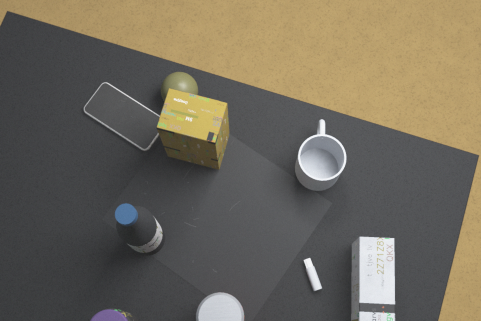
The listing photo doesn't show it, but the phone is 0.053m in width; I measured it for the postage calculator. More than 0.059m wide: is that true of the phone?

No

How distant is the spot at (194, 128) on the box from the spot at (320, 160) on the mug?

Approximately 0.207m

